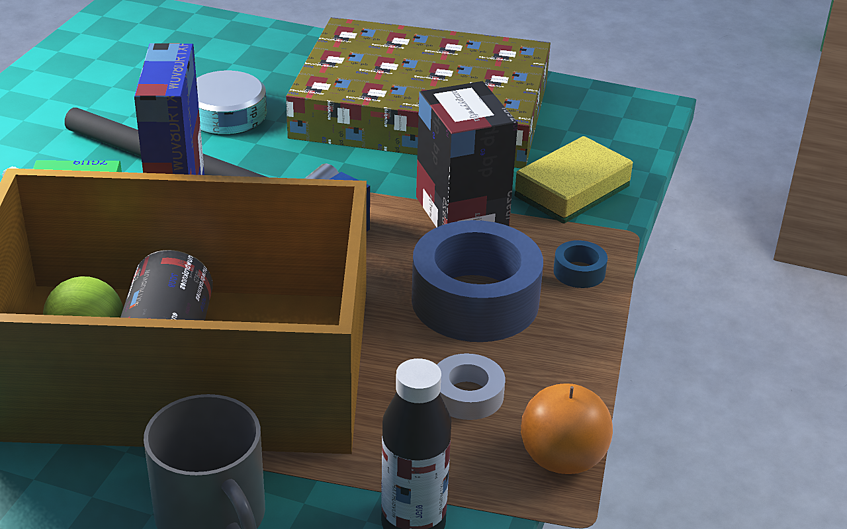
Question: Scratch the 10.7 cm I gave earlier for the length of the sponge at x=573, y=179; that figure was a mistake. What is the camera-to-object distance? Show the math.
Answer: True span ≈ 10.7 cm
Opposite edges: (528, 203), (619, 155)
Apparent span = √((619 − 528)² + (203 − 155)²) = 103 px
Focal length ≈ 1320 px
Depth = focal length × true span ÷ apparent span = 1320 × 10.7 ÷ 103 = 137.1 cm
